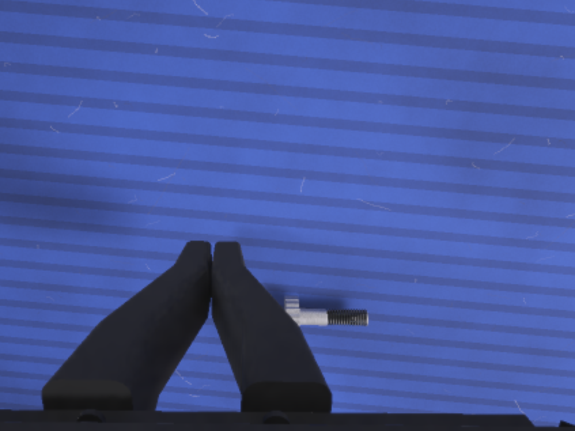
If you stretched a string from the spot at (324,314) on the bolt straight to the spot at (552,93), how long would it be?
About 131 mm.
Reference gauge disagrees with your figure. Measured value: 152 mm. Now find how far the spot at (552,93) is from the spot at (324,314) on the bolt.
I get 152 mm.
